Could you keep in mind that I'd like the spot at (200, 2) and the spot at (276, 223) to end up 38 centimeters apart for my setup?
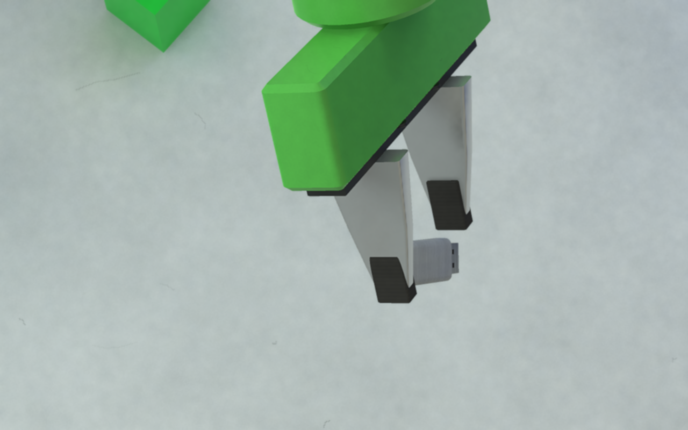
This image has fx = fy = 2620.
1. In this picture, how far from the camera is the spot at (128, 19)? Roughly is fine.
133 centimeters.
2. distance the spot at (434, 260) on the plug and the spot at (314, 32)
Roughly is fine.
36 centimeters.
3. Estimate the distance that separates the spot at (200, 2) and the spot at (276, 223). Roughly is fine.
12 centimeters.
